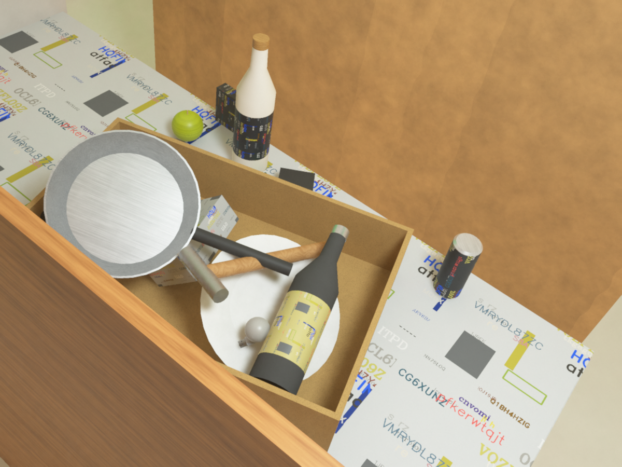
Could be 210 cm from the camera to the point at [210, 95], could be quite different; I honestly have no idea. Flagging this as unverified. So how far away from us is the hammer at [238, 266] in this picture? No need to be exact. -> 102 cm
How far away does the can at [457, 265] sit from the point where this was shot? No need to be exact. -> 114 cm
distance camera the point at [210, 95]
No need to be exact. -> 200 cm
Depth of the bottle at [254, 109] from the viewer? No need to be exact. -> 124 cm
